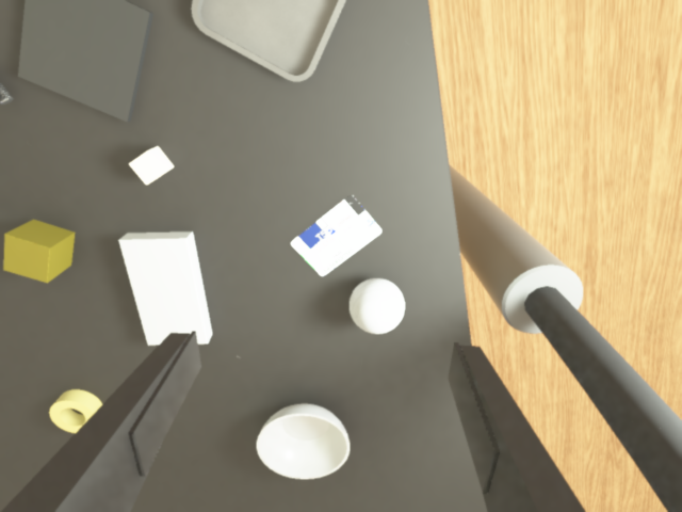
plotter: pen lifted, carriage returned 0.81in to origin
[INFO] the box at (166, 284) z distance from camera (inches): 17
